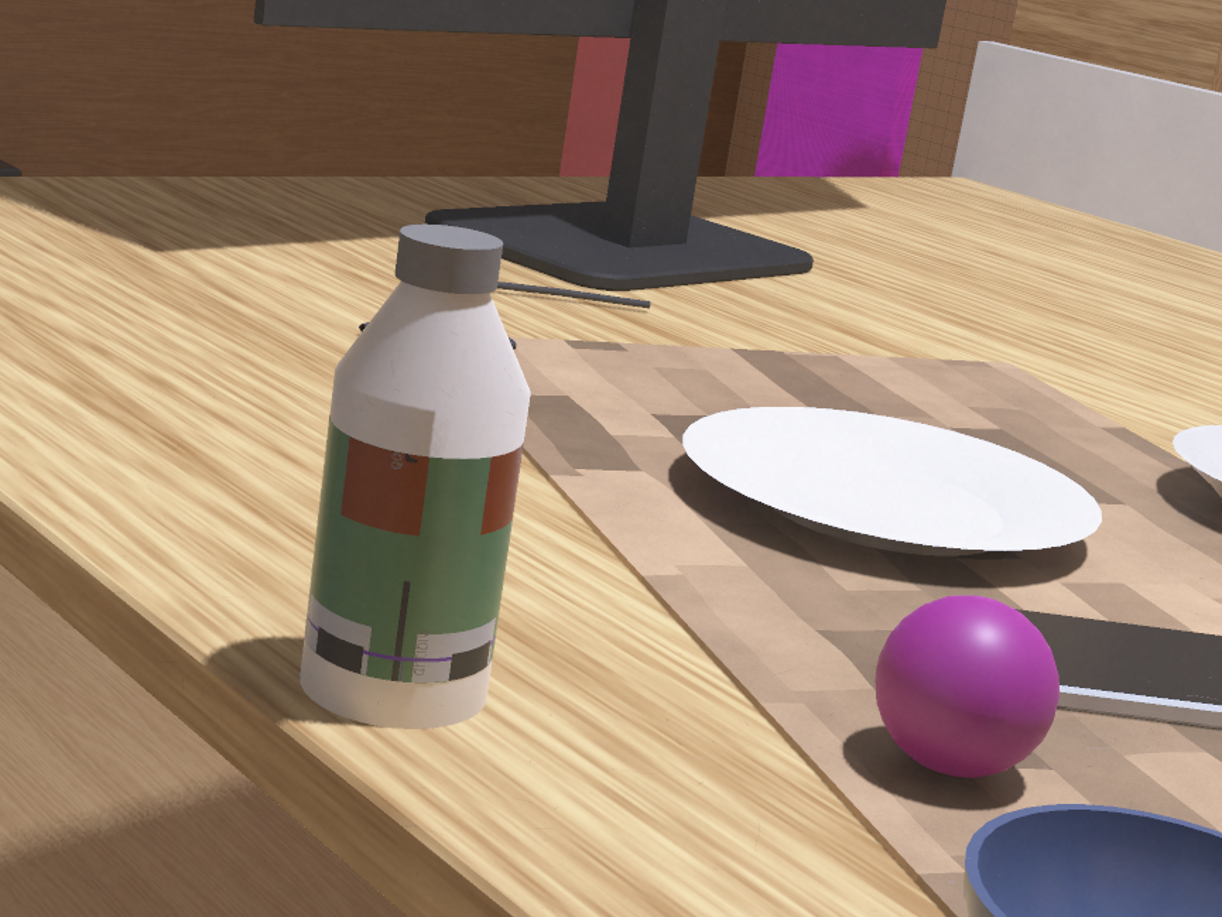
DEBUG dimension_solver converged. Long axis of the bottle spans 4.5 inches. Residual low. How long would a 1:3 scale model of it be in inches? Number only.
1.5
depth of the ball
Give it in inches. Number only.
17.7
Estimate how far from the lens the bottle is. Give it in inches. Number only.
17.5
